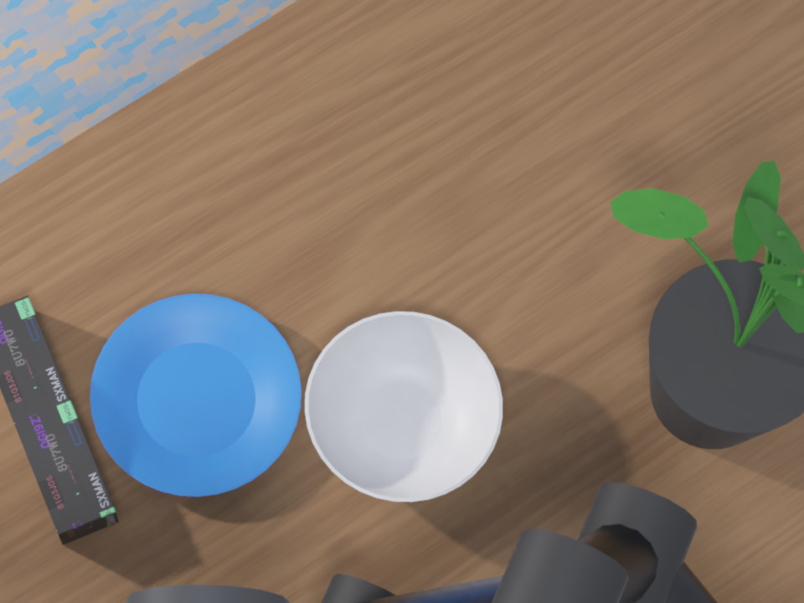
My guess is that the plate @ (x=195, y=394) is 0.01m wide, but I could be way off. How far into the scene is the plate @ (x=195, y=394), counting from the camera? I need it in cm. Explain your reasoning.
Actual size ≈ 17.5 cm
Edge pixels: (122, 468), (268, 322)
Size in pixels = √((268 - 122)² + (468 - 322)²) = 206 px
Focal length ≈ 2200 px
Distance = focal length · actual size / size in pixels = 2200 · 17.5 / 206 = 186.9 cm
